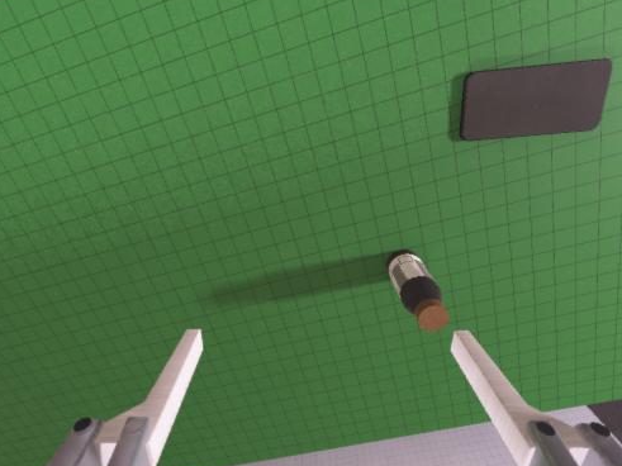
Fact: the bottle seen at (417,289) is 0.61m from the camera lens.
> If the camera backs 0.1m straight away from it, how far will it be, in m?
0.71m
